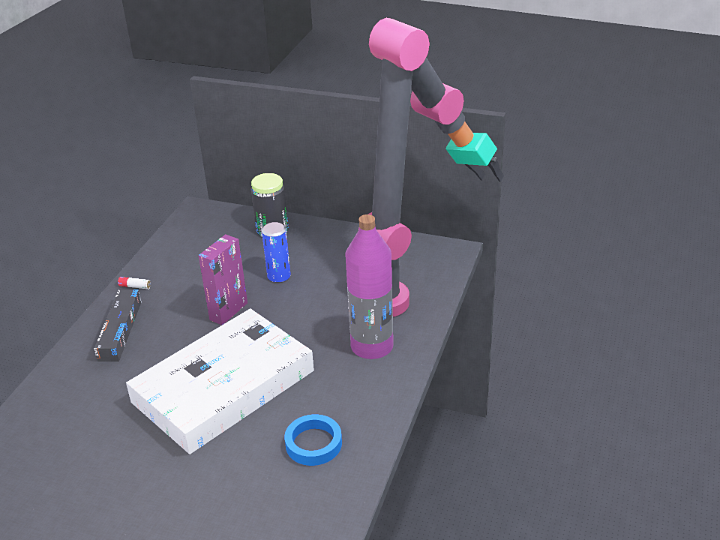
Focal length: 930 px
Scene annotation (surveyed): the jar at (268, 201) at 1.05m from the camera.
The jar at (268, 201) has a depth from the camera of 1.05m.
